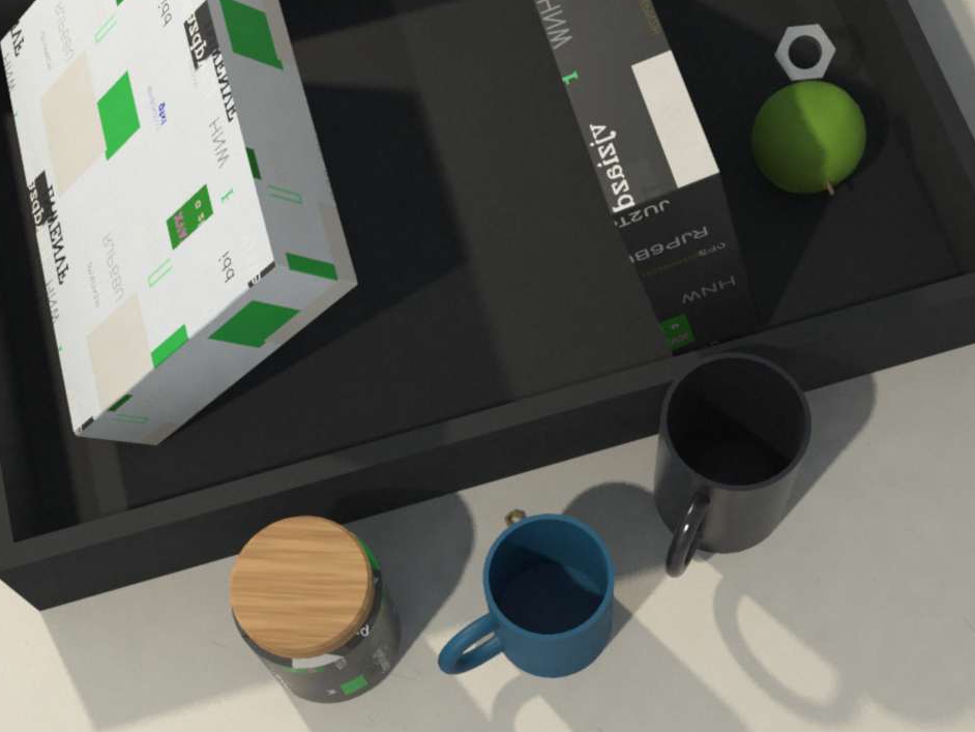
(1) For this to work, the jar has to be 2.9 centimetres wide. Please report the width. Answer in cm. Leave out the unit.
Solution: 7.7
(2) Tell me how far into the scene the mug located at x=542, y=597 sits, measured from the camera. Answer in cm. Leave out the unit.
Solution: 87.3
